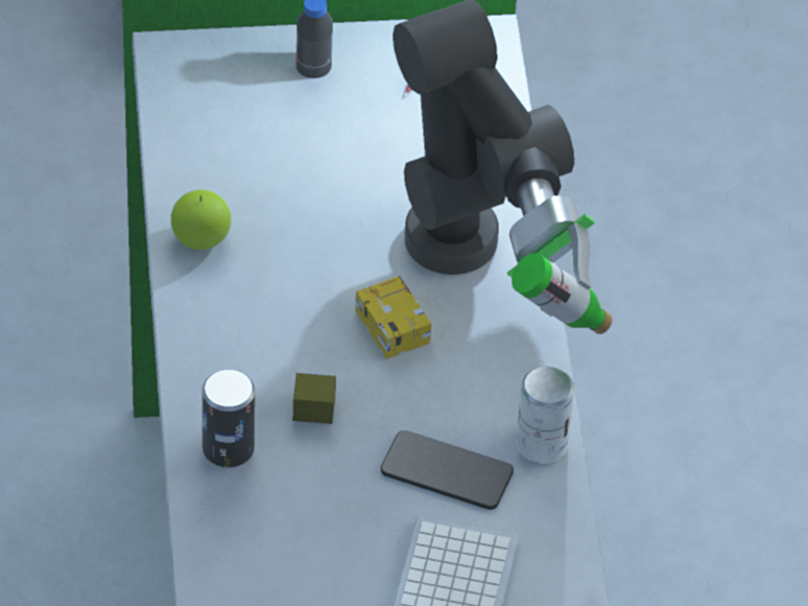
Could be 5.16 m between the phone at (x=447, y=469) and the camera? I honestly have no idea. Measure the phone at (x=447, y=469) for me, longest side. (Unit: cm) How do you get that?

Distance from the camera: about 512.8 cm
Edge pixels: (389, 451), (505, 488)
Span in pixels = sqrt((505 - 389)^2 + (488 - 451)^2) = 122 px
Focal length: about 4070 px
True span = distance from the camera * span in pixels / focal length = 512.8 * 122 / 4070 = 15.4 cm
